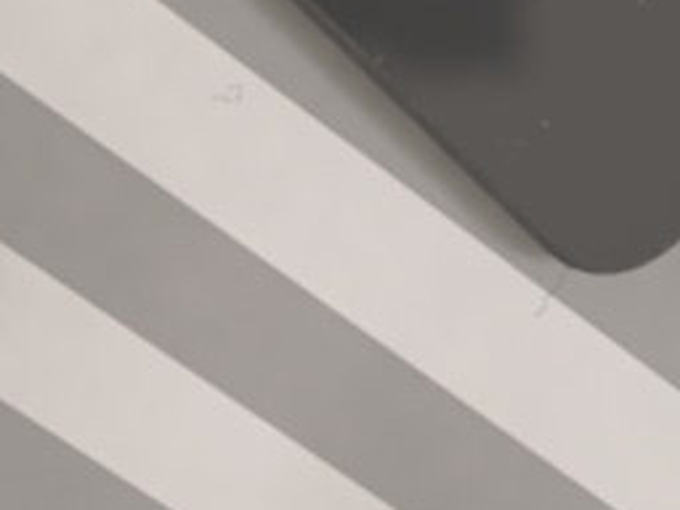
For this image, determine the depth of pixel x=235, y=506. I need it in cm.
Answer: 21.7 centimetres
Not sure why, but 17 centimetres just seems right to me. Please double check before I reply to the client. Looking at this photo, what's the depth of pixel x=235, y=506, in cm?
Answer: 21.7 centimetres
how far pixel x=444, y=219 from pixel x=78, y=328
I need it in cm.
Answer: 4.8 centimetres
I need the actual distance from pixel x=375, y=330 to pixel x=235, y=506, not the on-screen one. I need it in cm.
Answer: 3.2 centimetres
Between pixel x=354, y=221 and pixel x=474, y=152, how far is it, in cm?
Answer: 2 centimetres
